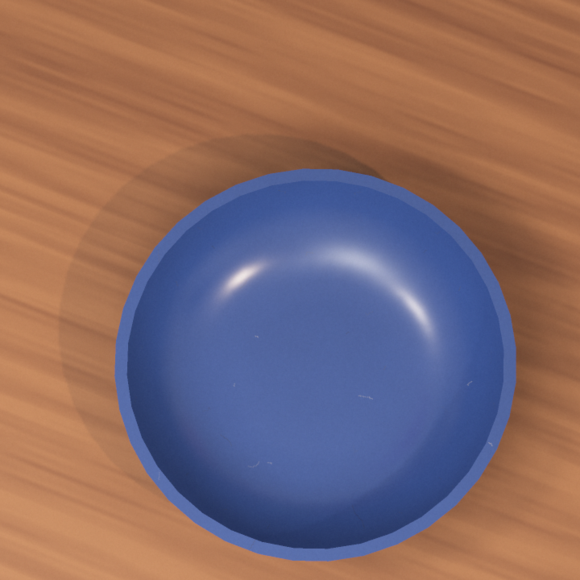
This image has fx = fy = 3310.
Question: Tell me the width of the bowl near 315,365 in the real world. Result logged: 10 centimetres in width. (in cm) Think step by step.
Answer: Physical size ≈ 10.0 cm (your figure)
Answer: 10.0 cm
